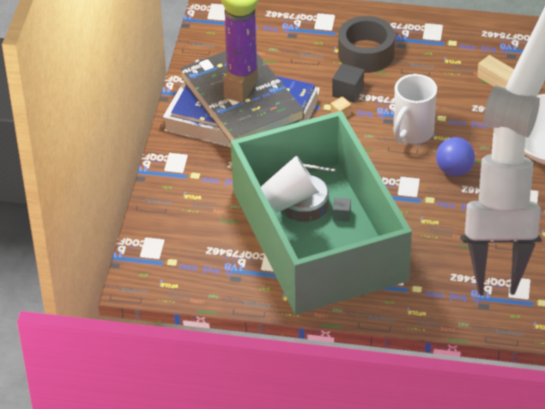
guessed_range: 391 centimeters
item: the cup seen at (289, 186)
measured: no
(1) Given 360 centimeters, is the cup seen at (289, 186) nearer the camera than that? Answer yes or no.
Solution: Yes.
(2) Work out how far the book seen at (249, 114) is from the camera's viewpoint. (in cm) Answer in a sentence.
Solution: That's 329 centimeters.
